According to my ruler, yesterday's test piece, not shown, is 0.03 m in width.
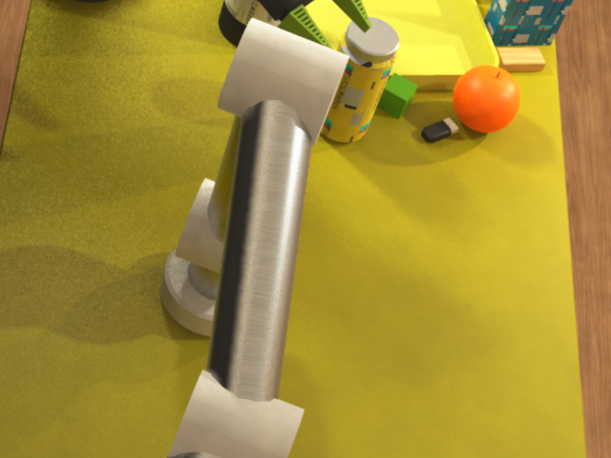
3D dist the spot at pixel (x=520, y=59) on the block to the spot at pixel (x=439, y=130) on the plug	0.19 m.
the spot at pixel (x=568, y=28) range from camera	3.44 m.
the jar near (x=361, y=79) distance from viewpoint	1.99 m.
